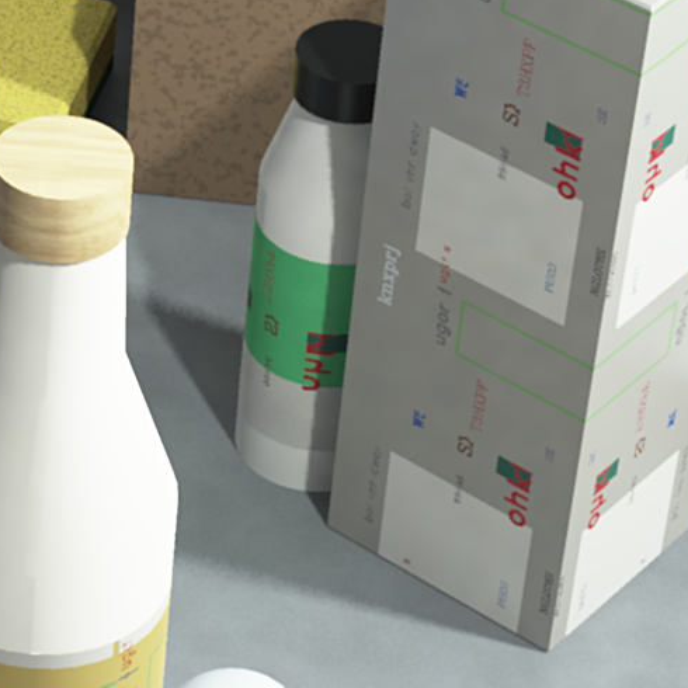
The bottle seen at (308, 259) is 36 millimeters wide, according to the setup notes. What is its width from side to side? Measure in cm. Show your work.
Physical size = 3.6 cm, as given
No estimate is needed, so the answer is 3.6 cm.
